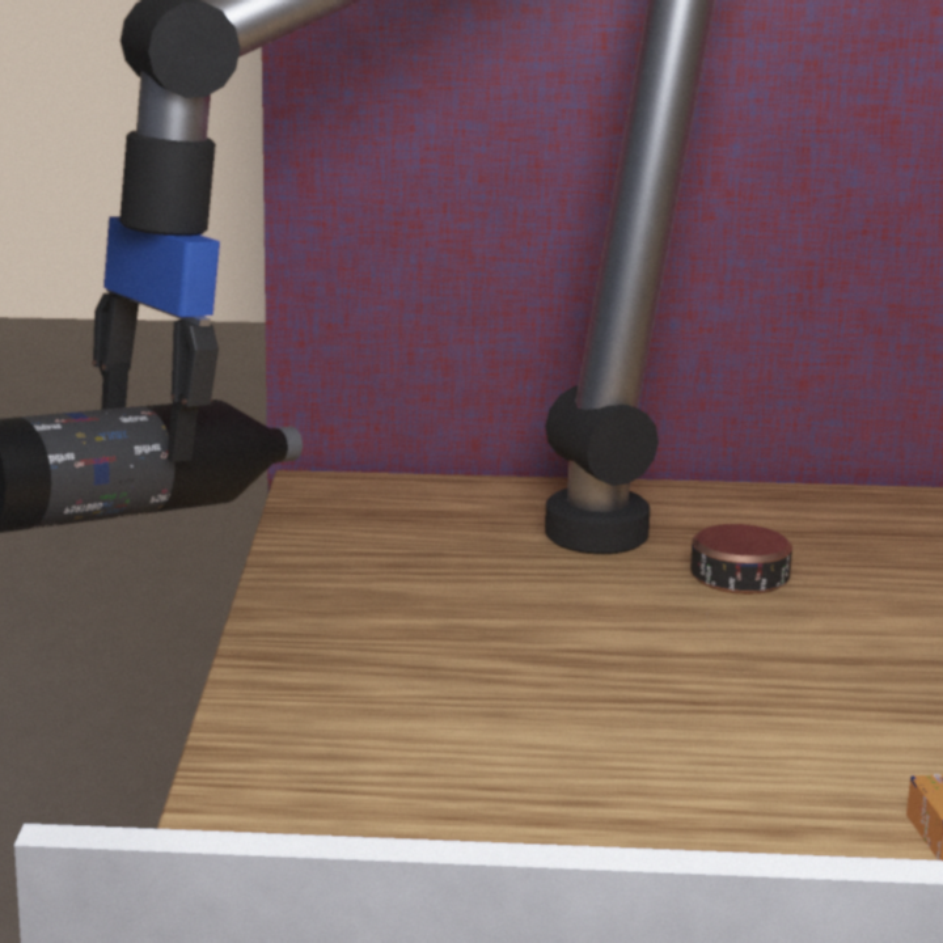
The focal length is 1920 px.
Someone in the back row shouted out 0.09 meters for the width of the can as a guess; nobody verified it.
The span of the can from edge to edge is 0.08 meters.
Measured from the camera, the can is 1.62 meters away.
